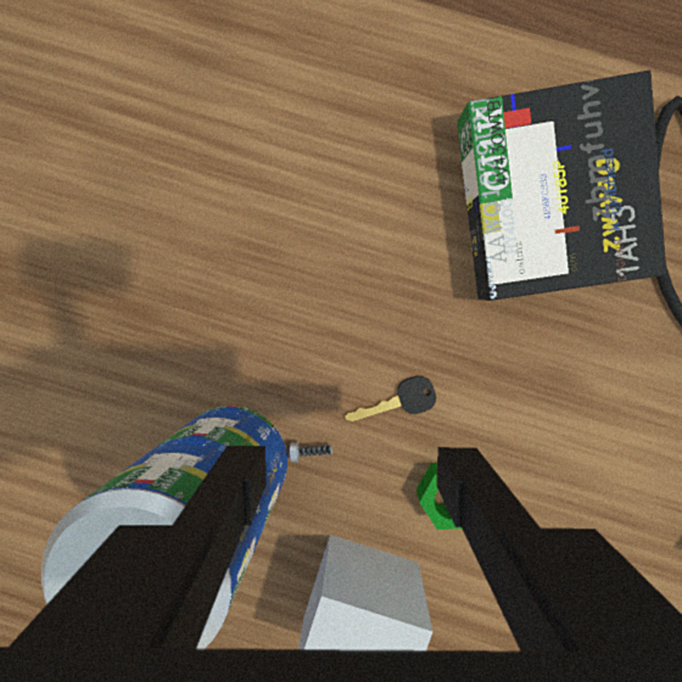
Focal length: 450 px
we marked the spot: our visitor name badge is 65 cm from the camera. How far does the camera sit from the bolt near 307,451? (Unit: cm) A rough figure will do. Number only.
26
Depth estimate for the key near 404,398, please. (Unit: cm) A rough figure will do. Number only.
26
